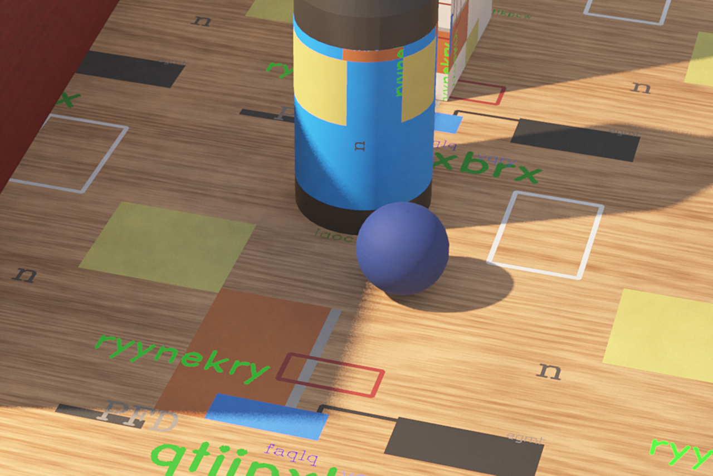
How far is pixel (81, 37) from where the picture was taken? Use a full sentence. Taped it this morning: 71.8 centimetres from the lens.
The distance between the lens and pixel (81, 37) is 71.8 centimetres.
